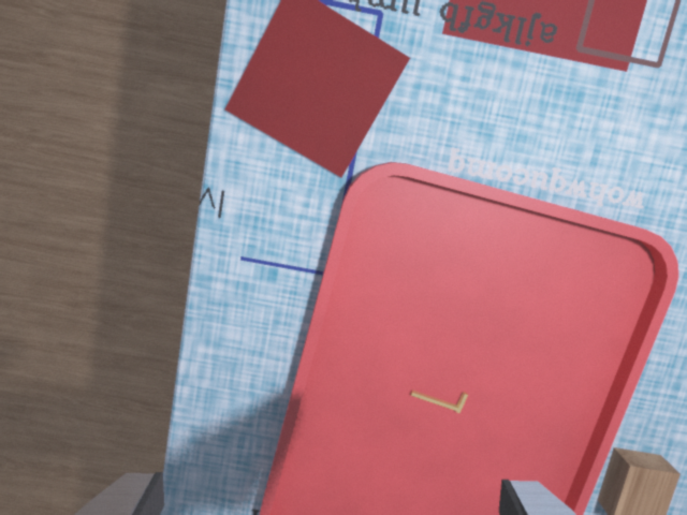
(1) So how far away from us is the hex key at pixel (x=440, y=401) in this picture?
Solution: 14.5 inches
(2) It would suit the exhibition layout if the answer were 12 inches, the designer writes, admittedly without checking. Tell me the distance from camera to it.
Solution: 14.5 inches
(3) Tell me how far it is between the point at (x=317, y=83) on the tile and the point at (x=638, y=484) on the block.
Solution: 13.1 inches
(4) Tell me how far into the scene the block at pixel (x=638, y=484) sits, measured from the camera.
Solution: 14.4 inches
